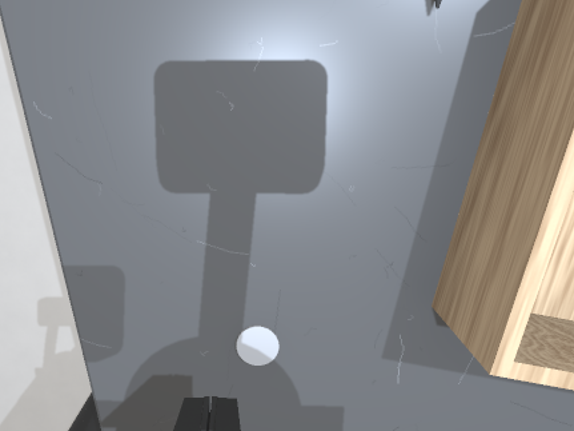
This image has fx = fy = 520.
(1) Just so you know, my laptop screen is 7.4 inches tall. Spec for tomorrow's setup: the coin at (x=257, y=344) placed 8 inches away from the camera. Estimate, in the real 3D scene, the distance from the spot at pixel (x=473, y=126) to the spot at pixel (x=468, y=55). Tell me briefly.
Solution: Around 1.1 inches.
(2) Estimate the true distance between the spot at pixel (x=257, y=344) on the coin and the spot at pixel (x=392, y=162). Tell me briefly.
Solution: 3.9 inches
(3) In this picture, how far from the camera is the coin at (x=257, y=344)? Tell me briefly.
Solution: The camera is 9.1 inches from the coin at (x=257, y=344).
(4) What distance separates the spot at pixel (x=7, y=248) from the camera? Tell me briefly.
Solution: 44 inches from the camera.
